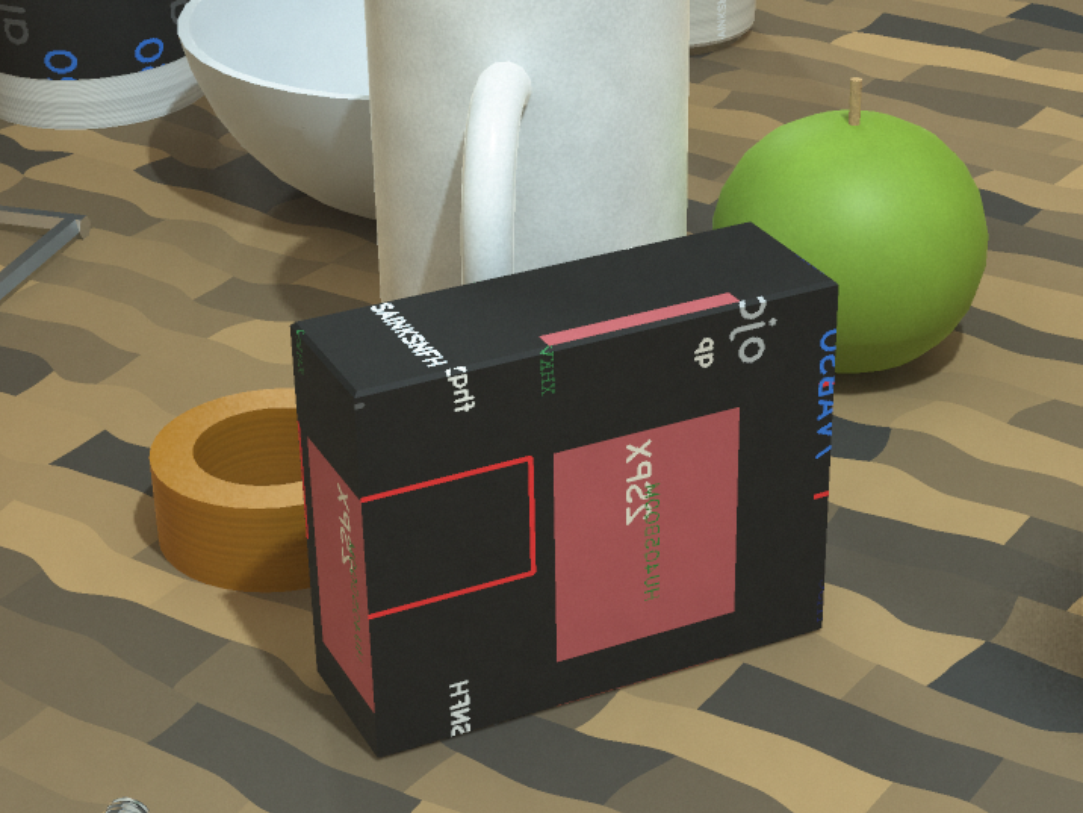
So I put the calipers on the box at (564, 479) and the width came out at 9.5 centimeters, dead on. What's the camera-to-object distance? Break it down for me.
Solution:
Physical span ~ 9.5 cm, as given
Edges: (307, 546), (831, 430)
Apparent span = sqrt((831 - 307)**2 + (546 - 430)**2) = 537 px
Focal length ~ 2340 px
Distance from the camera = focal length * physical span / apparent span = 2340 * 9.5 / 537 = 41.4 cm
